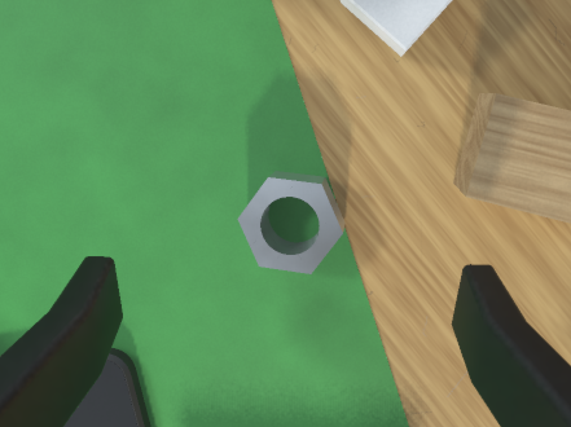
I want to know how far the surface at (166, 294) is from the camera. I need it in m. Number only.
0.23

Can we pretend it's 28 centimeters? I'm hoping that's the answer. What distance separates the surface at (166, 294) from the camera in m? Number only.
0.23

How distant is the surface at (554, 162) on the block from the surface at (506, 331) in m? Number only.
0.064

